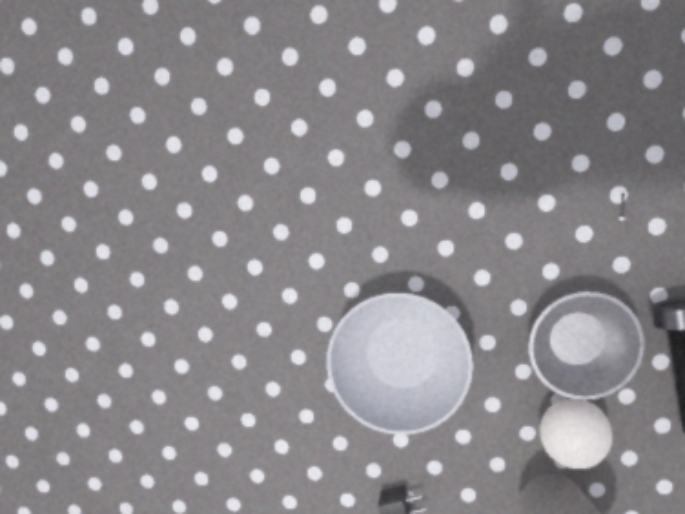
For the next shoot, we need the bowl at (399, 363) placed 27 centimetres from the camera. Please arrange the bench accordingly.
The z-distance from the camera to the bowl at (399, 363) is 45 centimetres.
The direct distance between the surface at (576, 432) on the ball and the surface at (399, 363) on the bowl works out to 16 centimetres.
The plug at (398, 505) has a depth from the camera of 43 centimetres.
